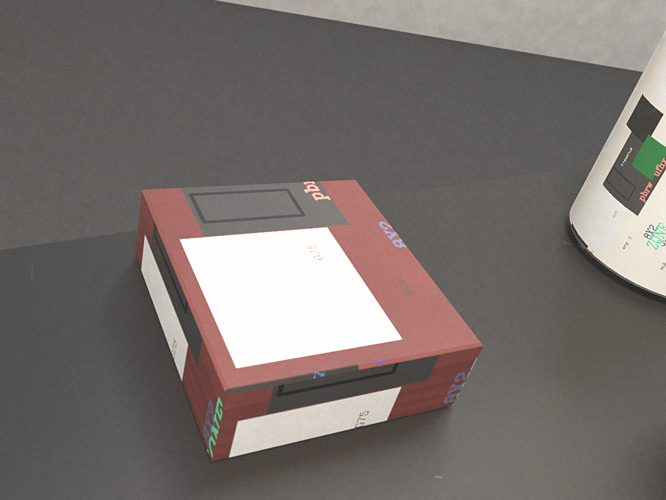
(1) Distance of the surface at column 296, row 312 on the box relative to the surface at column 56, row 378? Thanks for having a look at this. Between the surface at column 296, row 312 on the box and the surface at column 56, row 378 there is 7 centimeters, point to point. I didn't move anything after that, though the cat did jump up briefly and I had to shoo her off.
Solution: 7 centimeters
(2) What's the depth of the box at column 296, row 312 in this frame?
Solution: Around 20 centimeters
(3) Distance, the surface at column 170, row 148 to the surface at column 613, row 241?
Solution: Around 161 centimeters
